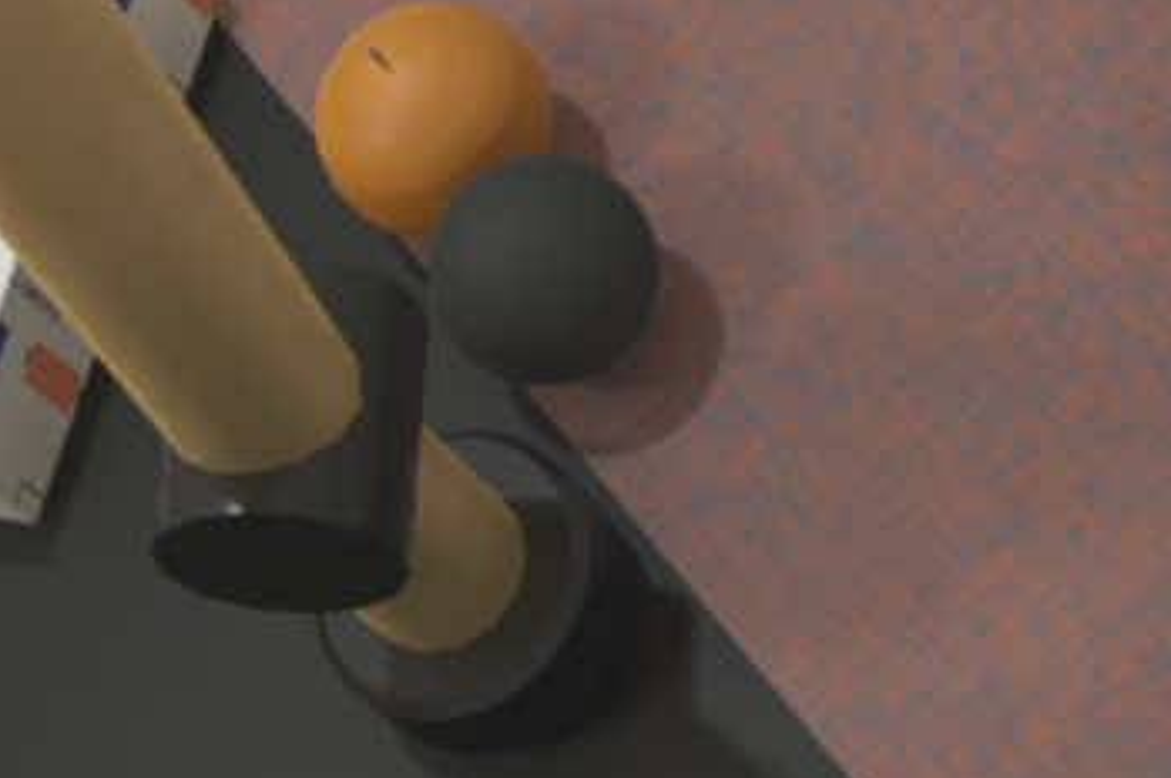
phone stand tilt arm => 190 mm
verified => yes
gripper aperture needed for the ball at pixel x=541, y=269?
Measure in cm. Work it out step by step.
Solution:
Distance from the camera: about 78.9 cm
Edges: (427, 269), (659, 269)
Apparent size = 659 - 427 = 232 px
Focal length: about 2820 px
True size = distance from the camera * apparent size / focal length = 78.9 * 232 / 2820 = 6.5 cm
